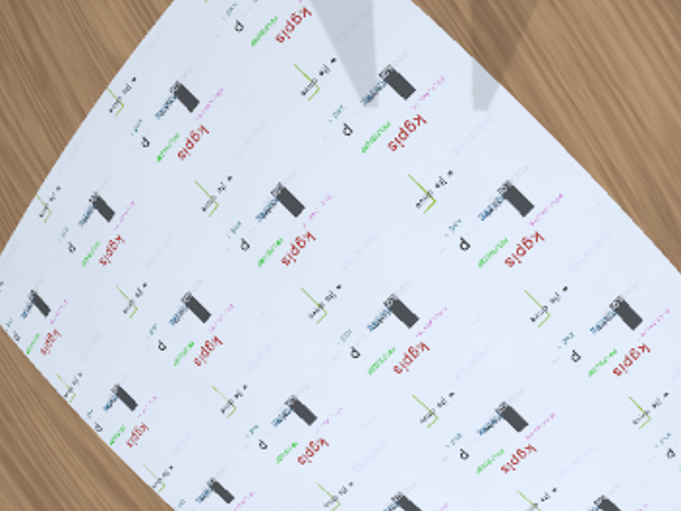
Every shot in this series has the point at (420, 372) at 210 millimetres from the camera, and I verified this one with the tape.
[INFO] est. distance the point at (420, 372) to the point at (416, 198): 58 millimetres
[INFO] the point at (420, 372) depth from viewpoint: 210 millimetres
